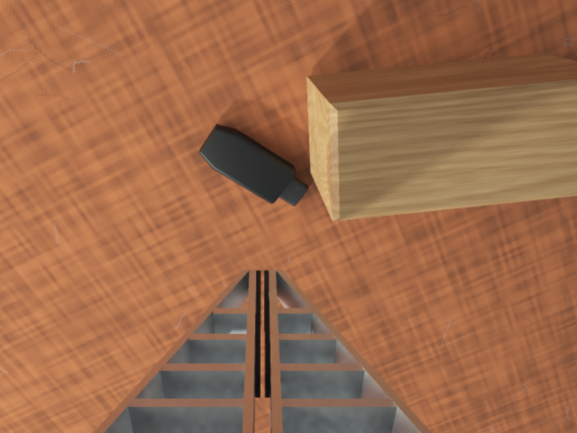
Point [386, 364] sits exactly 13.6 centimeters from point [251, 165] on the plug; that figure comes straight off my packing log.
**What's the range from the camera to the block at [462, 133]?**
Roughly 16.8 centimeters

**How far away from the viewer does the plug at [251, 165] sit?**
Roughly 21.1 centimeters

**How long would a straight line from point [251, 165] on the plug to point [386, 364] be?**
13.6 centimeters

